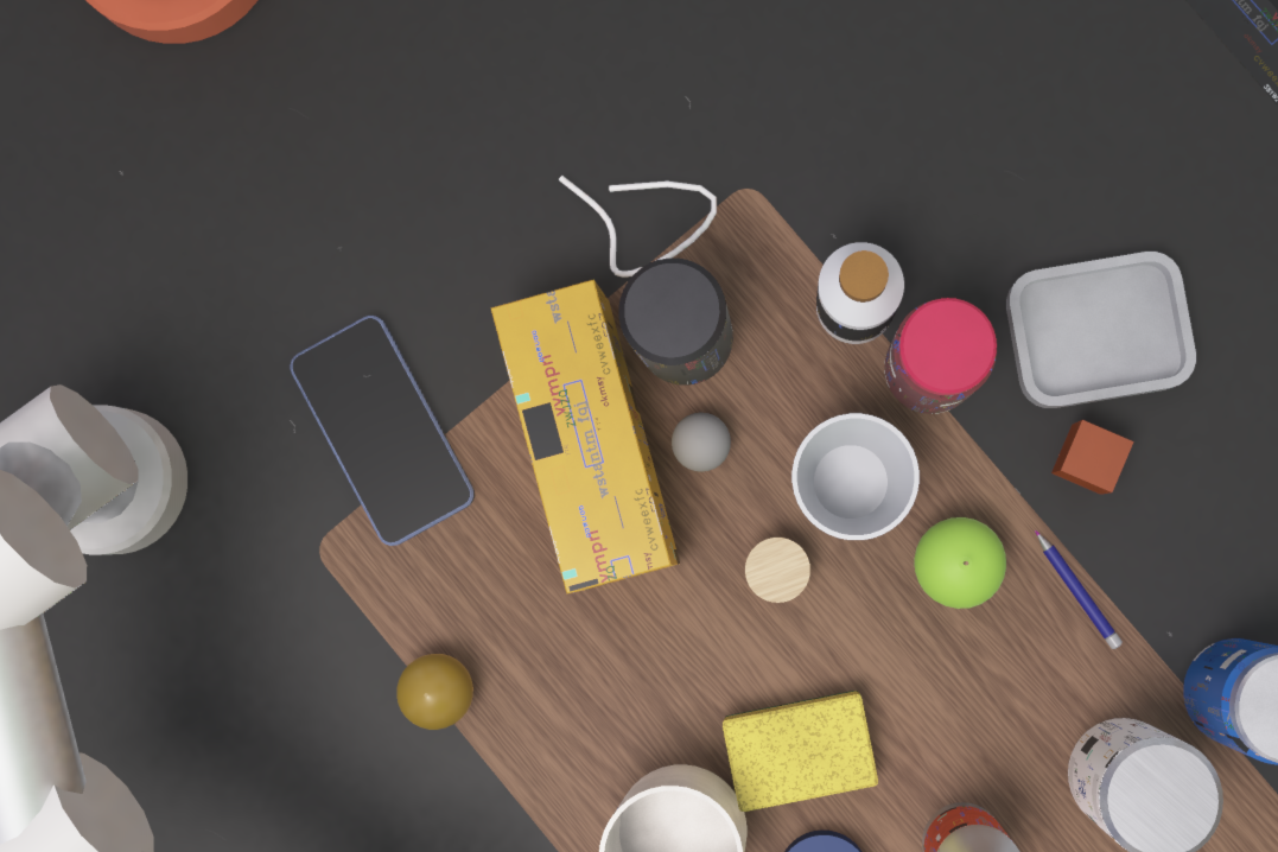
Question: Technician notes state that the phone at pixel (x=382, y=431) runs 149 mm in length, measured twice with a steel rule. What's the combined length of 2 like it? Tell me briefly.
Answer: That comes to 298 mm.

